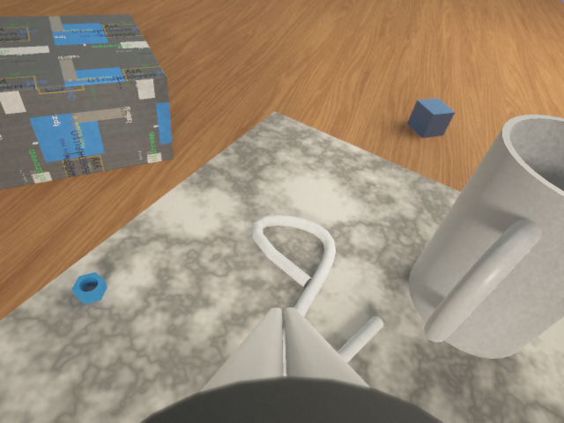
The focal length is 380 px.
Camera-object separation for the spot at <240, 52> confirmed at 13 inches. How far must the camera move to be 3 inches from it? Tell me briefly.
That would be 10 inches.
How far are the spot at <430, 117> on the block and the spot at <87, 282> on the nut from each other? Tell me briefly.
Straight line: 9.1 inches.
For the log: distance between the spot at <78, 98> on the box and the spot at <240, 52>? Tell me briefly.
Straight line: 7.5 inches.
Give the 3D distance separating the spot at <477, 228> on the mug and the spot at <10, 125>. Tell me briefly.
Straight line: 7.6 inches.
